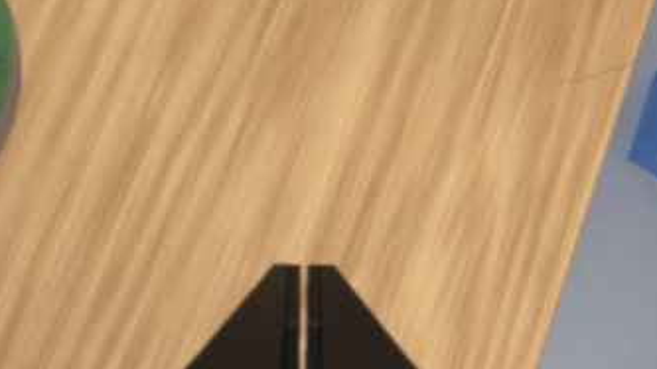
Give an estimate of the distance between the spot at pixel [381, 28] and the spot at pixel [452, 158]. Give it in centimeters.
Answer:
approximately 3.1 cm
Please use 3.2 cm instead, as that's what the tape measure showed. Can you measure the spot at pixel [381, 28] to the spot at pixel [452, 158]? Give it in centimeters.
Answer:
3.2 cm
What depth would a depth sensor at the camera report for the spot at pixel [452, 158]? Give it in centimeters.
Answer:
approximately 15.2 cm
